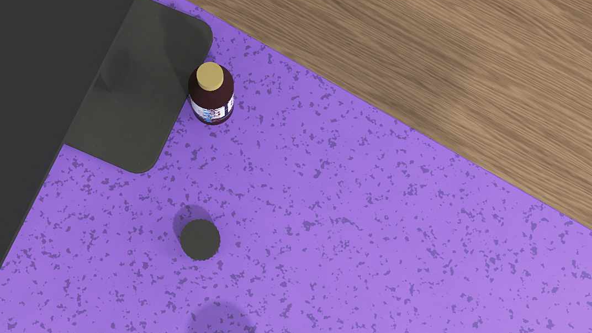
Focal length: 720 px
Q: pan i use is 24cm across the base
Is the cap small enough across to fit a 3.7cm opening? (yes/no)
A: no
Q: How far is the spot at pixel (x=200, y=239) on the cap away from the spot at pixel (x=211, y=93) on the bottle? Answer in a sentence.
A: They're about 17.7cm apart.
